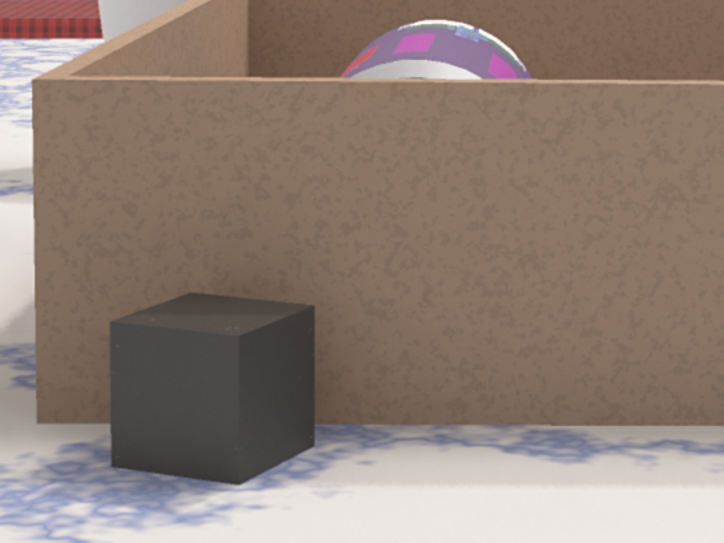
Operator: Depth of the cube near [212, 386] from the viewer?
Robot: 43.4 cm
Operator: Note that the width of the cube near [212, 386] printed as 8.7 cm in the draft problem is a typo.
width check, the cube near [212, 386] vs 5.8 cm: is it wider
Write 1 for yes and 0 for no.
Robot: 0
